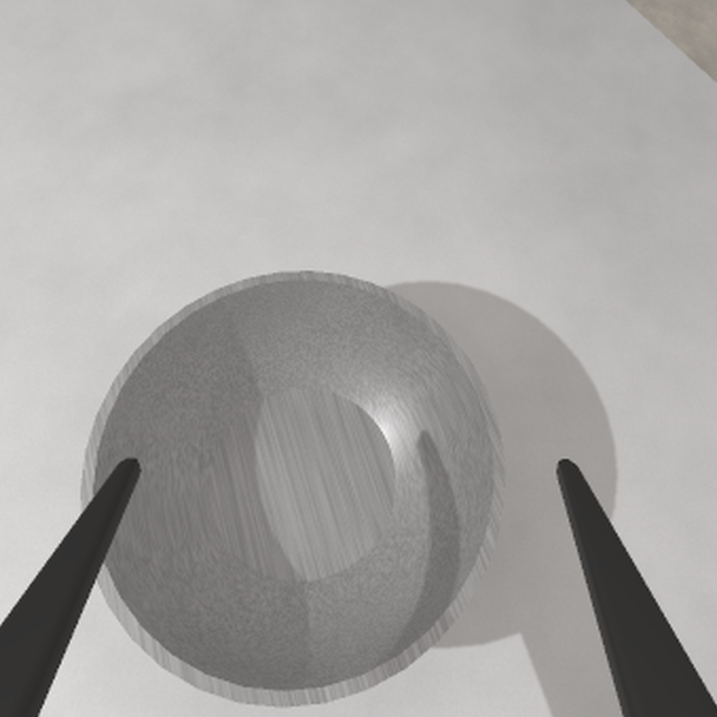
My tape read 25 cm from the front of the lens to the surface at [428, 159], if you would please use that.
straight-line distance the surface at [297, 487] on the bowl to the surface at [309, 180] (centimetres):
12.1
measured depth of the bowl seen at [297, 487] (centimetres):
19.9
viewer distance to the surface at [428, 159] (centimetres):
25
